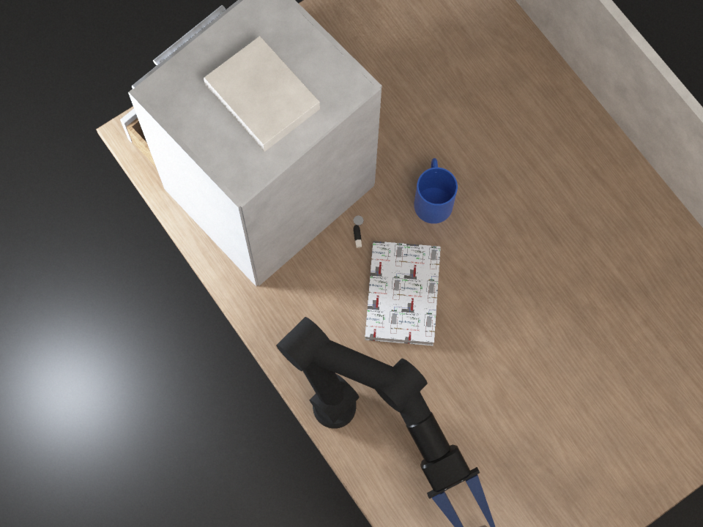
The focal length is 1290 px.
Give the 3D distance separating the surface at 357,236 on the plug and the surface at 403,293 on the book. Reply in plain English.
It's about 0.16 m.
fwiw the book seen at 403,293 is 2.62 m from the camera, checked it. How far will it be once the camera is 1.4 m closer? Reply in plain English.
Going by the figure you gave, it's 1.22 m.
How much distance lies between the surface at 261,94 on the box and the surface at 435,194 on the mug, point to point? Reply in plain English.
0.61 m
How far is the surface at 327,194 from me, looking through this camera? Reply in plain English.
2.51 m from the camera.
